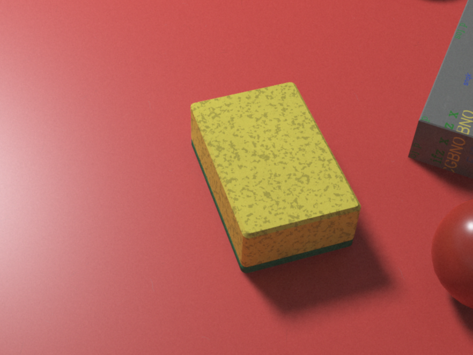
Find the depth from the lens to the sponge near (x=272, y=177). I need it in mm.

488 mm

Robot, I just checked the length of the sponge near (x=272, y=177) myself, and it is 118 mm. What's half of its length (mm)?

59 mm

